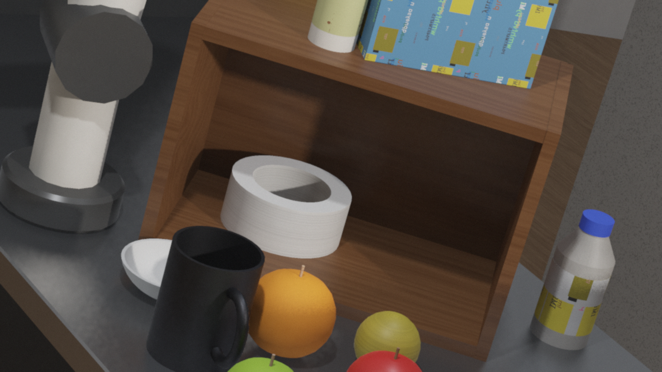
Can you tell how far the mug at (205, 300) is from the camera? Around 1.66 meters.
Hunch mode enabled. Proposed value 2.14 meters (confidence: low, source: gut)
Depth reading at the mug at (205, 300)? It's roughly 1.66 meters from the lens.
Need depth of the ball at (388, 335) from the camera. Maybe 1.74 meters.
